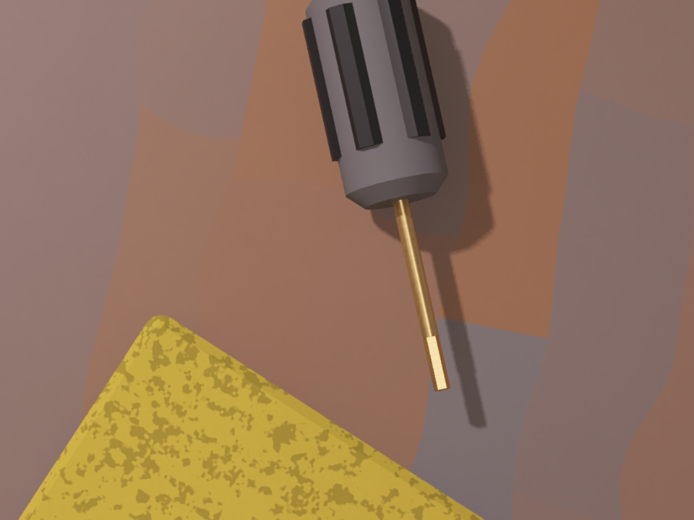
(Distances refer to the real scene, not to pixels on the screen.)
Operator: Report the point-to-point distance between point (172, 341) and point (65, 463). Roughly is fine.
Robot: I'd say 1 inch.
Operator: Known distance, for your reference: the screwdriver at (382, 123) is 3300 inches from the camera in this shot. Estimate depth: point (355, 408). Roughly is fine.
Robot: About 21 inches from the camera.
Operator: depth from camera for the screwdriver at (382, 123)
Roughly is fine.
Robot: About 20 inches, going by the photo. Is 3300 inches a typo?
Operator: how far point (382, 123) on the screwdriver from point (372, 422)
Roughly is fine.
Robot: The distance is about 2 inches.
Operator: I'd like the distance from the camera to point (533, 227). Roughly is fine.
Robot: 21 inches from the camera.
